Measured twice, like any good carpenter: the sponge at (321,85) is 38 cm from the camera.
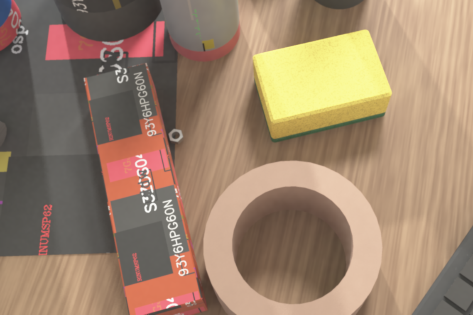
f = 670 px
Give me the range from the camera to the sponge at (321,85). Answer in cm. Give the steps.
Depth ≈ 38.0 cm (from the question)
Answer: 38.0 cm
